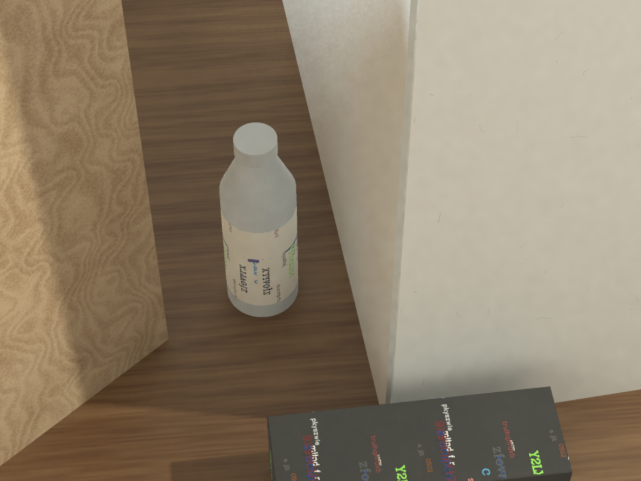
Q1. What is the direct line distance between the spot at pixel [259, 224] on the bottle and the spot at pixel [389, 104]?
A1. 21.5 cm

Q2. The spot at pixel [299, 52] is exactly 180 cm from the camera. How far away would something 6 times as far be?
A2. 1080 cm

